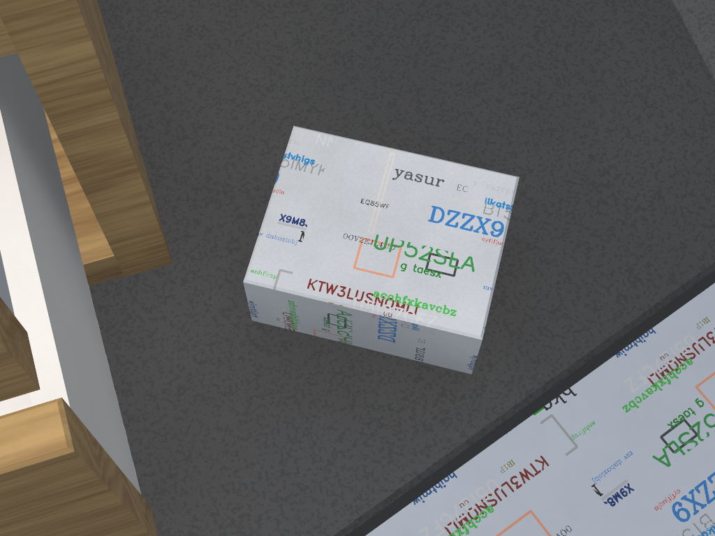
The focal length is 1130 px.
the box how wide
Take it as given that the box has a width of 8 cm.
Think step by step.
True size = 8.0 cm (from the question)
So the width is 8.0 cm.
